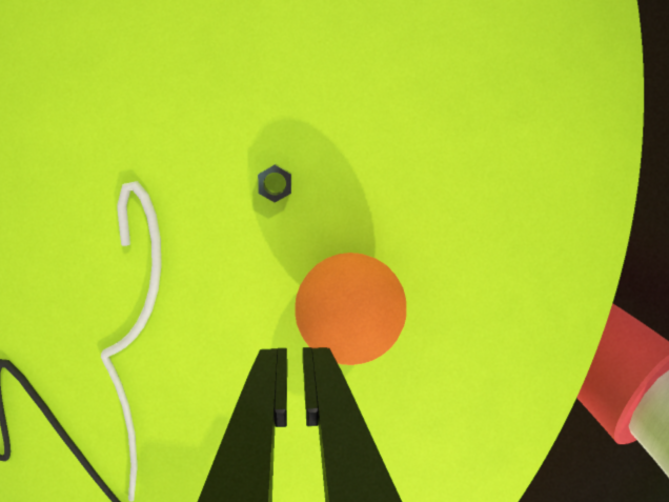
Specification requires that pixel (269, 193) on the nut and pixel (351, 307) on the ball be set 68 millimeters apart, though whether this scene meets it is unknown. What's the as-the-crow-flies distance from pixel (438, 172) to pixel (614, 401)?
231 millimeters.
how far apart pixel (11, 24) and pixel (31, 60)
29 millimeters.
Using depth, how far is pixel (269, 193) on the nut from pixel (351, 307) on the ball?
55 millimeters.
